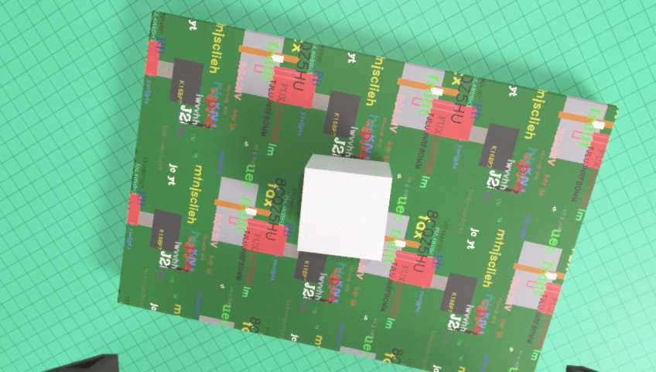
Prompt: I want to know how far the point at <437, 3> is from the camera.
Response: about 28.9 centimeters

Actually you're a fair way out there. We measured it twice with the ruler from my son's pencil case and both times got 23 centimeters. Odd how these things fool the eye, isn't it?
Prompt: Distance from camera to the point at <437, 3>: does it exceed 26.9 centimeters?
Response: no

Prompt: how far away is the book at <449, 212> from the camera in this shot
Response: about 23.2 centimeters

